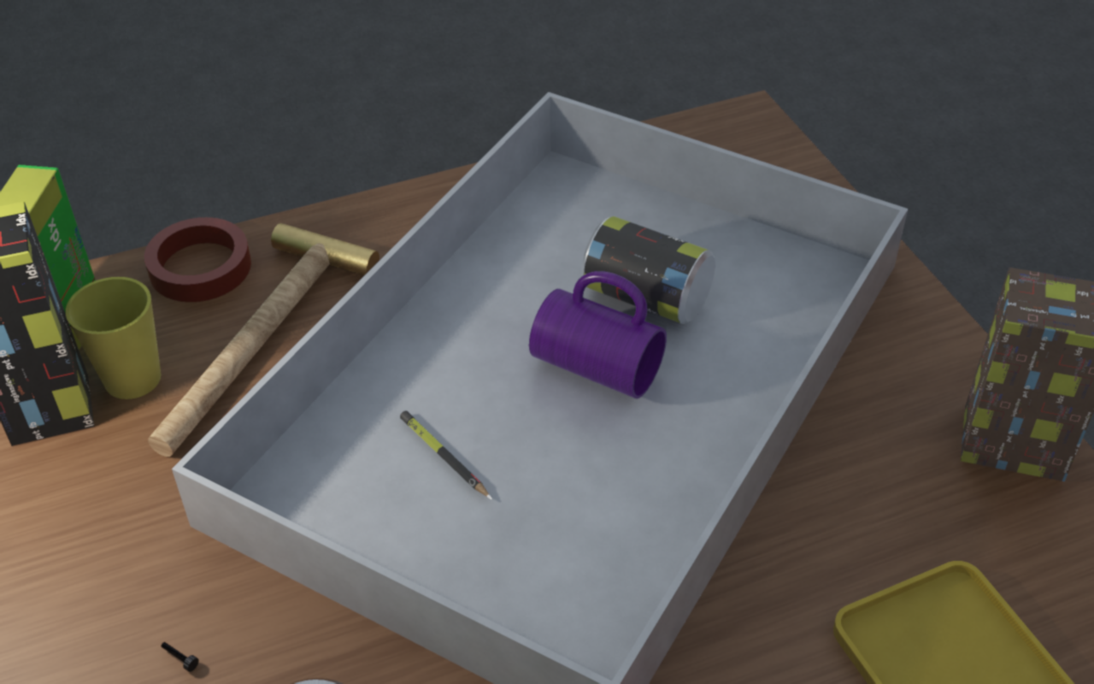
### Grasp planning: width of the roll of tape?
My estimate is 9.9 cm.

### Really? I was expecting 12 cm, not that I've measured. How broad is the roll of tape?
Around 9.9 cm across.

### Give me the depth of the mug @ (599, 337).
Close to 117.9 cm.

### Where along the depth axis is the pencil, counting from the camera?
It's 115.6 cm away.

